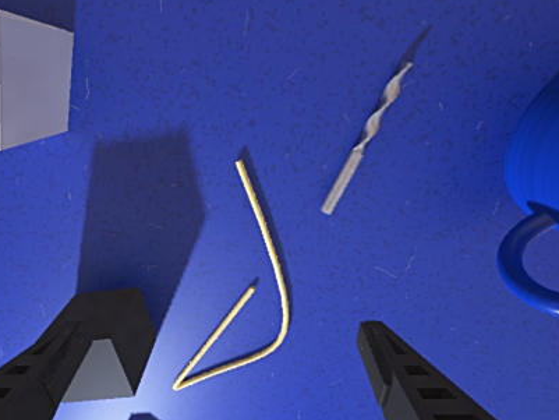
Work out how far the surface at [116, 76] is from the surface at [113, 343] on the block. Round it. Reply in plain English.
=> Close to 13 cm.
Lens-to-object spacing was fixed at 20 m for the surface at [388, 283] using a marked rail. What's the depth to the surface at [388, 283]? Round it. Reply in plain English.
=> 20 m can't be right. It looks like about 20 cm.
